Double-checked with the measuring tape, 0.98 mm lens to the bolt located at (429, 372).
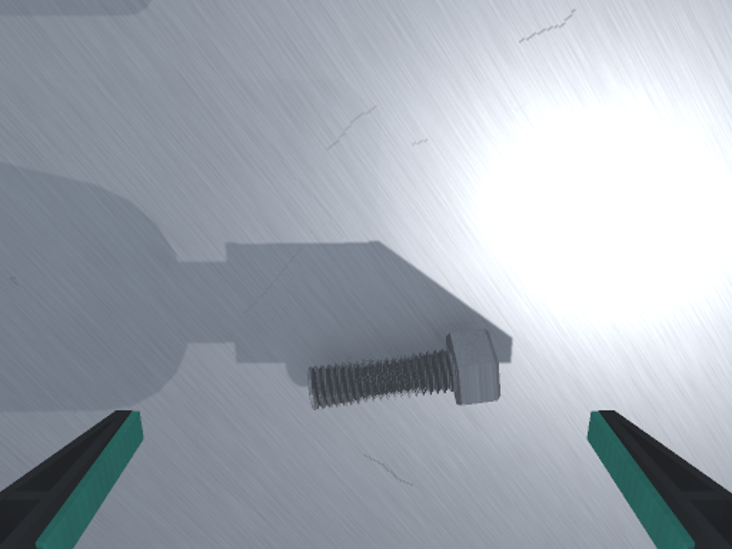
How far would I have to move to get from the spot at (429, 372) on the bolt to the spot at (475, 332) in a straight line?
13 mm
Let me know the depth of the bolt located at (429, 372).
Roughly 116 mm. The 0.98 mm figure must have the wrong number or unit.
